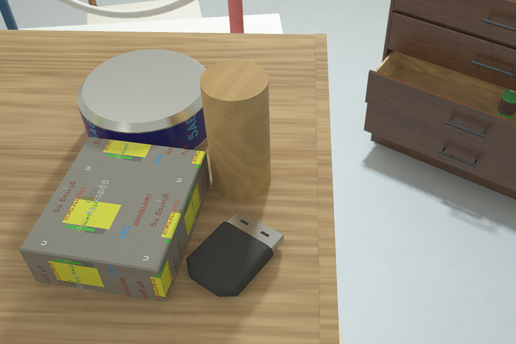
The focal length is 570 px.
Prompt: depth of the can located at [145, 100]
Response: roughly 353 mm

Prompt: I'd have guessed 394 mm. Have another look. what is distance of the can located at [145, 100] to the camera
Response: roughly 353 mm

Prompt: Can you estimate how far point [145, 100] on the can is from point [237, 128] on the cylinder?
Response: roughly 83 mm

